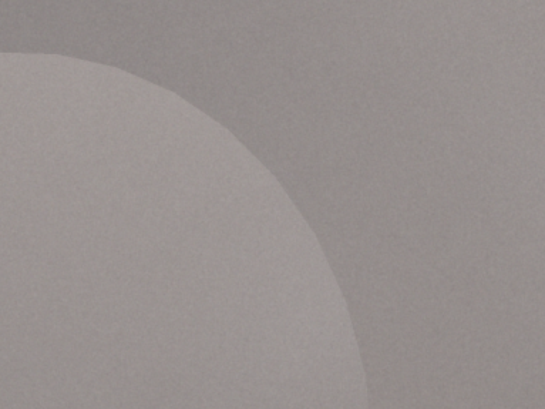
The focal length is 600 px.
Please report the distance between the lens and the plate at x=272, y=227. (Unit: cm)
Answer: 10.9cm
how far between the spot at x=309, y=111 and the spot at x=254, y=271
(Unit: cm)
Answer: 3cm
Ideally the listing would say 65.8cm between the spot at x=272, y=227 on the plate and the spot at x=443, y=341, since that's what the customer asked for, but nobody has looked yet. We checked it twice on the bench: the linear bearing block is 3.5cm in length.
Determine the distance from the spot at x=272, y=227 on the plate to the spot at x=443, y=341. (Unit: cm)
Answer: 3.5cm
